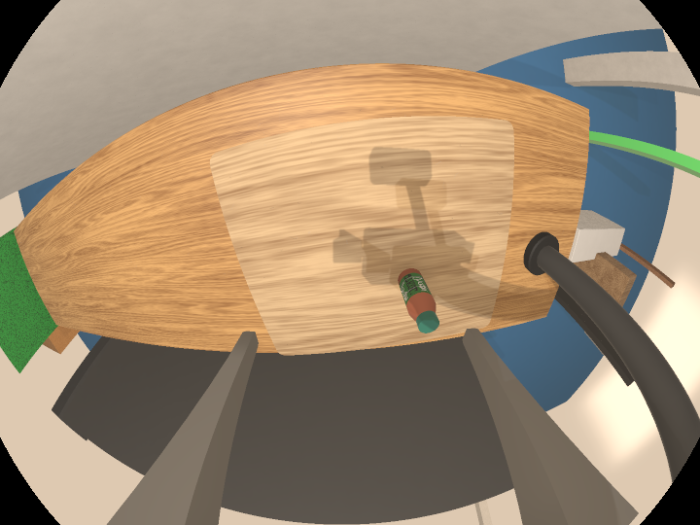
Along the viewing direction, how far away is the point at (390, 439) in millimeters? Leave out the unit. 574
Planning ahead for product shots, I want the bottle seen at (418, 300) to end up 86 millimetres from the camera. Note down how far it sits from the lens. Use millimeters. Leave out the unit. 326
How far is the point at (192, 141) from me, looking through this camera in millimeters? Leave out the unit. 285
